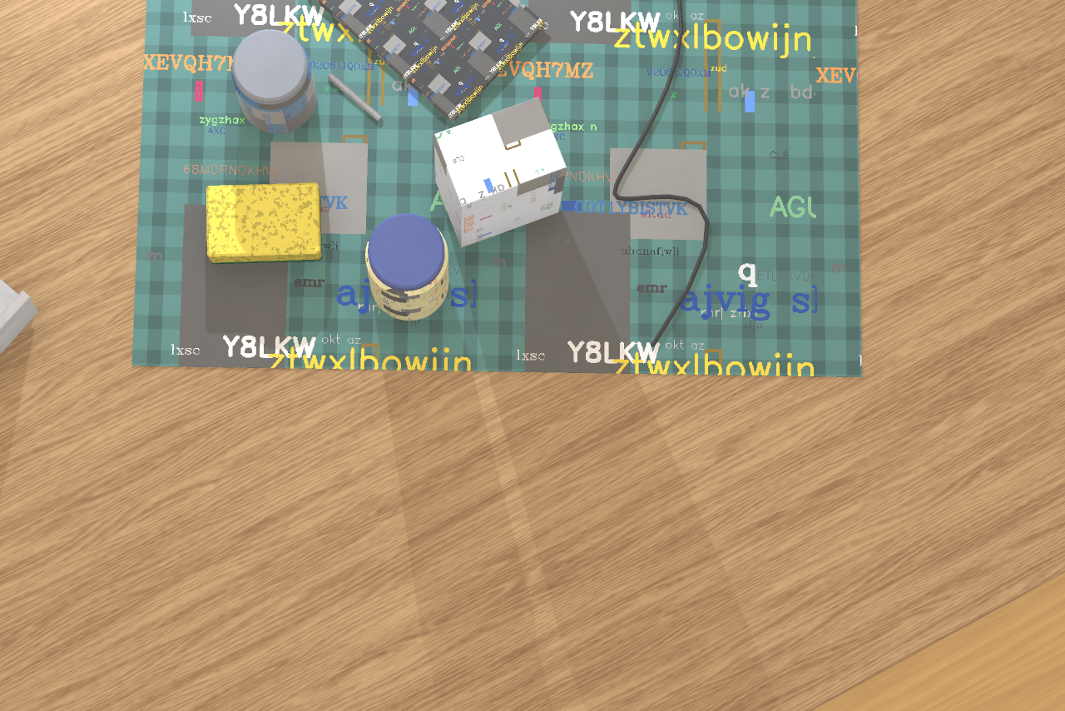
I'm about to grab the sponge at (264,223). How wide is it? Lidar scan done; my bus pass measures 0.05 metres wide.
0.07 metres
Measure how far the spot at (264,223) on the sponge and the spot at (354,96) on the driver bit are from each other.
0.15 metres
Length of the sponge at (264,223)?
0.1 metres
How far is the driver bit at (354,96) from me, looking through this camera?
2.05 metres
